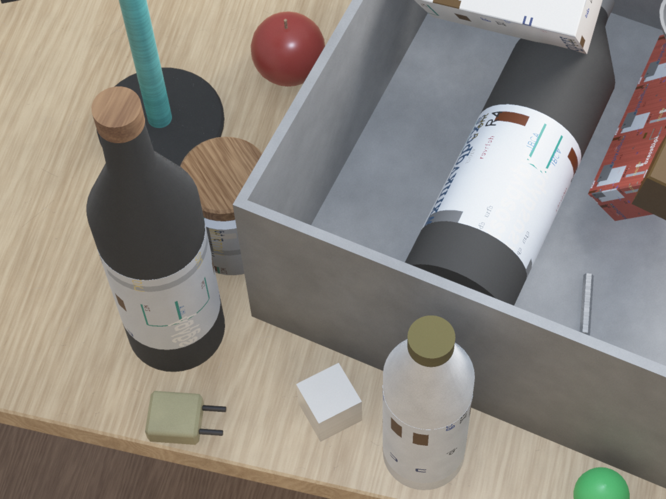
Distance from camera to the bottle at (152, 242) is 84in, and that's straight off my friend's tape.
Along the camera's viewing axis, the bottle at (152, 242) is 84in out.
